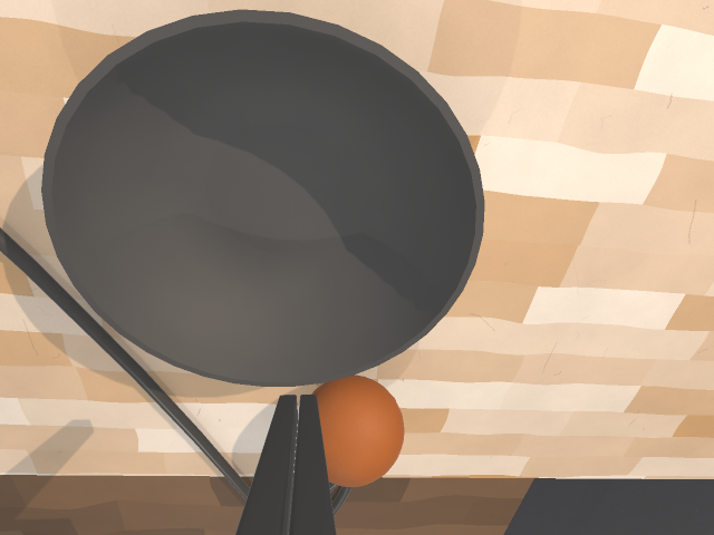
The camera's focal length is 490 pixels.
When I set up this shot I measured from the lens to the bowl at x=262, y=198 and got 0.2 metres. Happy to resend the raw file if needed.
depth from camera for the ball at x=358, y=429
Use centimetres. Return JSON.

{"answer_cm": 22.9}

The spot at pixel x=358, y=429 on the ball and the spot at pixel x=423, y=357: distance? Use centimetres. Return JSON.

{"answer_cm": 5.8}

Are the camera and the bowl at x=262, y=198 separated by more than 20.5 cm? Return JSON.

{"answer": false}

